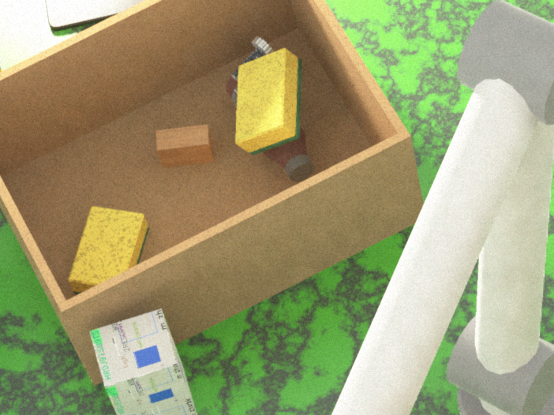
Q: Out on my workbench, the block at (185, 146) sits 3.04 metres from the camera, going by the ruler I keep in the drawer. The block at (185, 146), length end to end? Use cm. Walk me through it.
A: Depth = 304.0 cm (given)
Opposite edges: (157, 149), (212, 142)
Span in pixels = √((212 - 157)² + (149 - 142)²) = 55 px
Focal length ≈ 2780 px
Actual span = depth · span in pixels / focal length = 304.0 · 55 / 2780 = 6.0 cm
